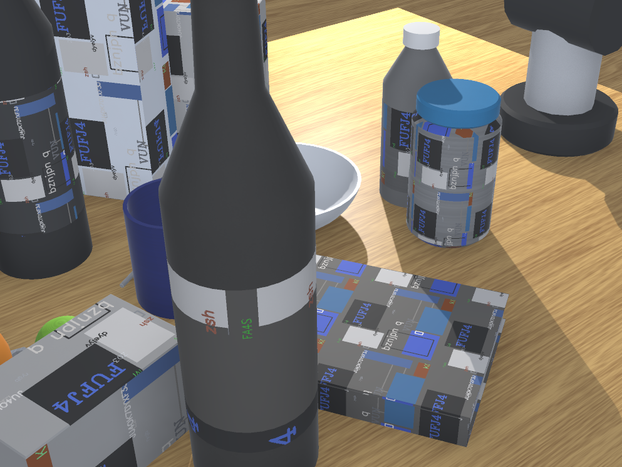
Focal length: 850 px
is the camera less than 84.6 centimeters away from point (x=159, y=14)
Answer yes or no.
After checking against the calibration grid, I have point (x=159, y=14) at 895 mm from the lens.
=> No.
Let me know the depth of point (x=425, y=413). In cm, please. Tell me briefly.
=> That's 64.2 centimeters.
